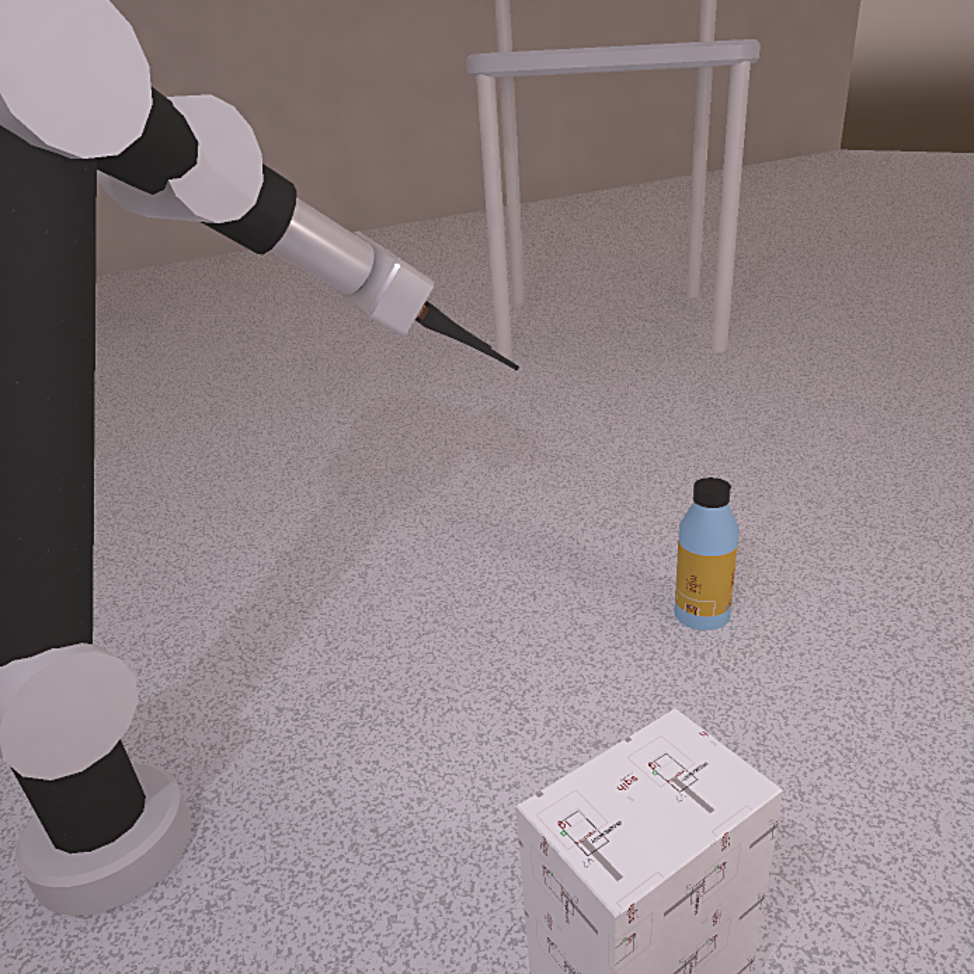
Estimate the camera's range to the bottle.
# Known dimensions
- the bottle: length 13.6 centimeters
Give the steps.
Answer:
True span ≈ 13.6 cm (your figure)
Endpoints: (699, 629), (714, 477)
Span in pixels = √((714 − 699)² + (629 − 477)²) = 153 px
Focal length ≈ 770 px
Depth = focal length × true span ÷ span in pixels = 770 × 13.6 ÷ 153 = 68.4 cm
